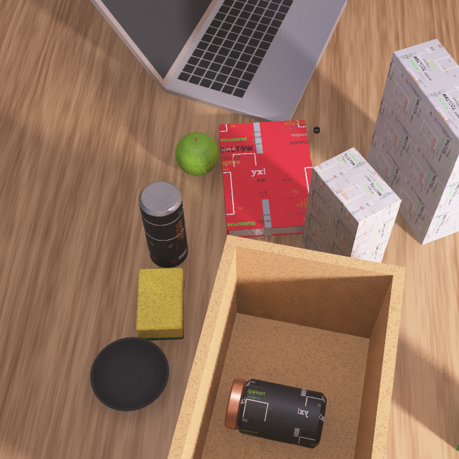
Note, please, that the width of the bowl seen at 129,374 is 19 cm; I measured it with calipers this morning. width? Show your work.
True size ≈ 19.0 cm (your figure)
There's nothing to calculate: the width is 19.0 cm.
